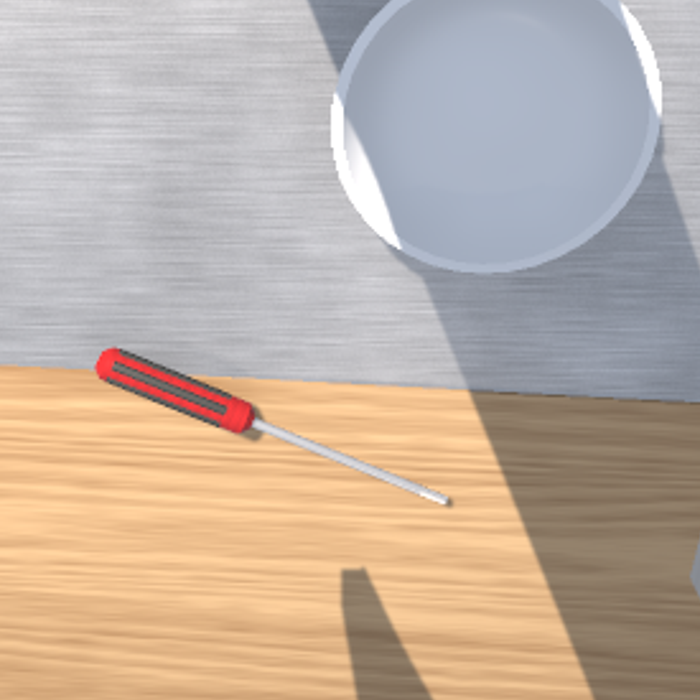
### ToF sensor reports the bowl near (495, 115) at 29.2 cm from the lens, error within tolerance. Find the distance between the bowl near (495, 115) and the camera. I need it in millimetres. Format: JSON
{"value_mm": 292}

